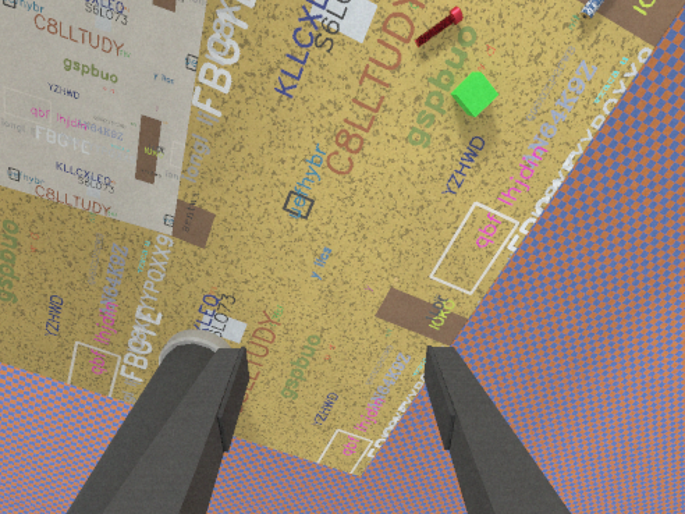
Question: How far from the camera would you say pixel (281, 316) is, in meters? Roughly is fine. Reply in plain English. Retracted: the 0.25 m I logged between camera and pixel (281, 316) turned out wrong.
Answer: Somewhere near 0.49 m.

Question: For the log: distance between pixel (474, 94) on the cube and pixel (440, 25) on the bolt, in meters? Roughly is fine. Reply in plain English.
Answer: Estimated: 0.06 m.

